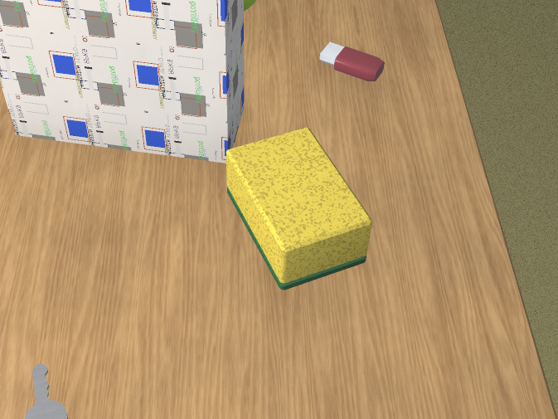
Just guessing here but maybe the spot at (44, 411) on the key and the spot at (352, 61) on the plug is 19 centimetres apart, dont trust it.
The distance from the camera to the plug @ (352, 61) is 64.6 centimetres.
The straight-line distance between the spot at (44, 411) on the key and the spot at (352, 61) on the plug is 35.4 centimetres.
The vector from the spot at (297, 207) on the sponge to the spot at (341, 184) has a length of 3.5 centimetres.
